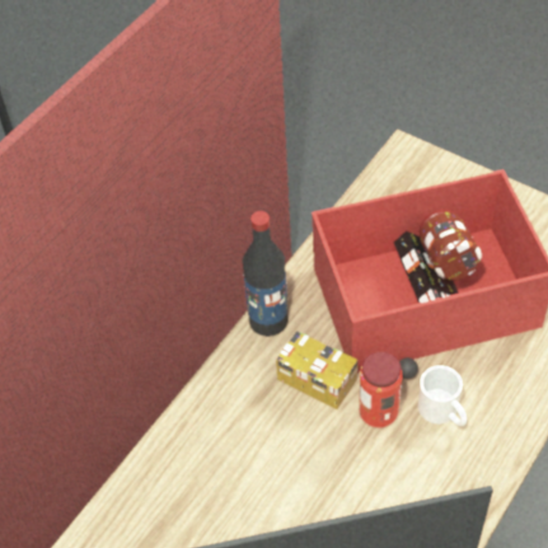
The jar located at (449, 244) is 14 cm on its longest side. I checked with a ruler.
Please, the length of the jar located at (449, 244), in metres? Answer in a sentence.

The span of the jar located at (449, 244) along its longest direction is 0.14m.

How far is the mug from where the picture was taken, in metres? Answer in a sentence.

The range from the camera to the mug is 1.96m.

